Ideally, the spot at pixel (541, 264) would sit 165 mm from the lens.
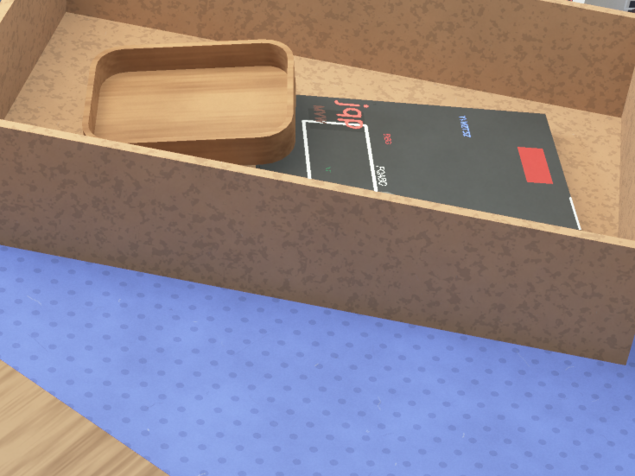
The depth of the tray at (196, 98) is 1077 mm.
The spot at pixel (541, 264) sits 929 mm from the camera.
